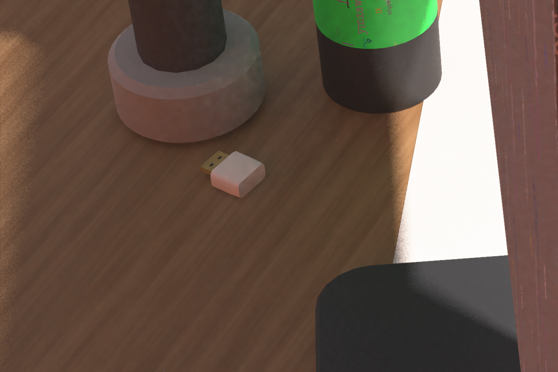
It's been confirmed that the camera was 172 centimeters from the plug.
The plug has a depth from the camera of 172 centimeters.
